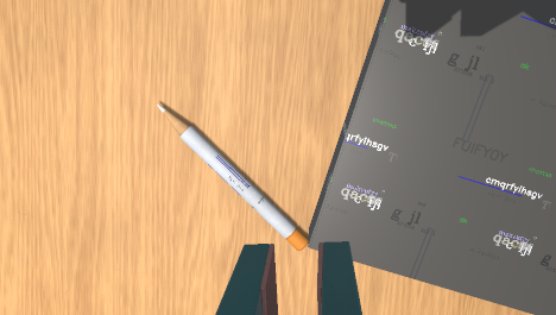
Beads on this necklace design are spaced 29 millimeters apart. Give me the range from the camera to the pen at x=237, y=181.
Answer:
The z-distance from the camera to the pen at x=237, y=181 is 395 millimeters.
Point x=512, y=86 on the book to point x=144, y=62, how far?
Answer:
The distance from point x=512, y=86 on the book to point x=144, y=62 is 196 millimeters.
